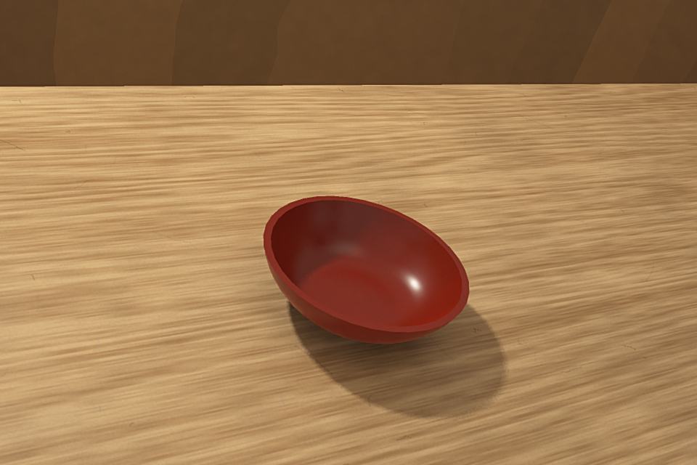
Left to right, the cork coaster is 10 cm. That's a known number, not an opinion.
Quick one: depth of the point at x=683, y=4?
93 cm
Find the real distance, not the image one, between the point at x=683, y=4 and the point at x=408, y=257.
64 cm
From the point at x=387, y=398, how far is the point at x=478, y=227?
14 cm
